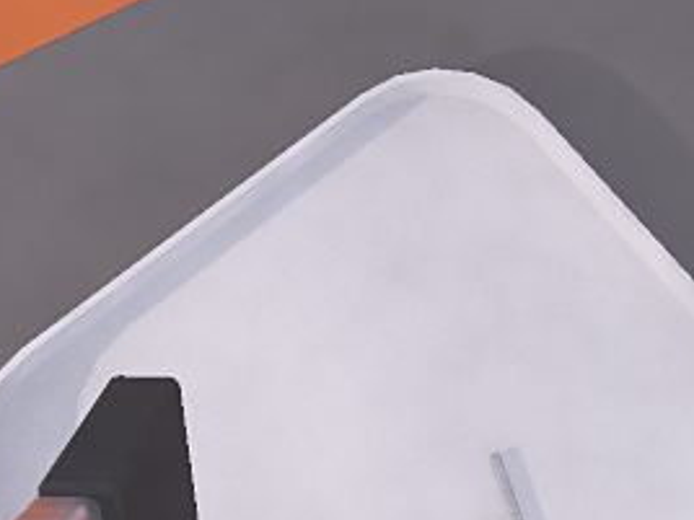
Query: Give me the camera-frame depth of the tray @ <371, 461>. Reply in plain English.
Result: Seen from the camera, the tray @ <371, 461> lies at a depth of 305 mm.
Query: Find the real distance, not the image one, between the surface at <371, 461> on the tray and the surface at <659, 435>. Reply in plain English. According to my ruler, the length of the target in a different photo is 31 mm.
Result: The vector from the surface at <371, 461> on the tray to the surface at <659, 435> has a length of 79 mm.
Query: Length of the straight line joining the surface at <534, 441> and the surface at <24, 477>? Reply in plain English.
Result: As the crow flies, the surface at <534, 441> to the surface at <24, 477> is 133 mm.
